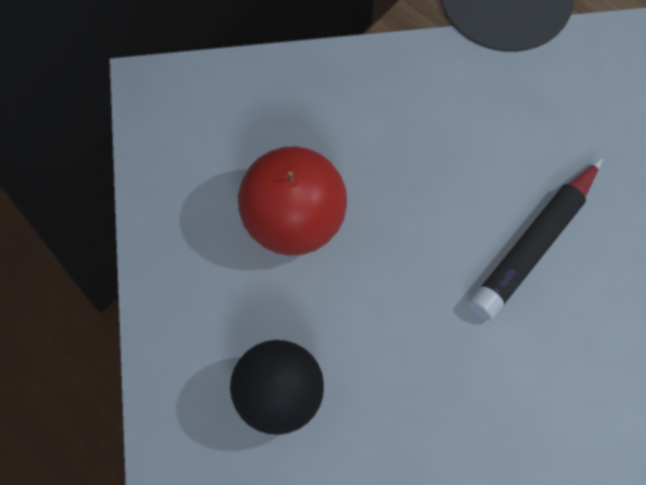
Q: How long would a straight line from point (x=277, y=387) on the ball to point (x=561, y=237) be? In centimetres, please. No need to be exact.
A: 22 centimeters
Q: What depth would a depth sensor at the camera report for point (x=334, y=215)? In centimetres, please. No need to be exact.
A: 60 centimeters
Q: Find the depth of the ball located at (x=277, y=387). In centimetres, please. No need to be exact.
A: 56 centimeters
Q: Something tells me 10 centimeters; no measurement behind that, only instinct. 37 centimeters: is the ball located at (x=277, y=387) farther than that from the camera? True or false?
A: True
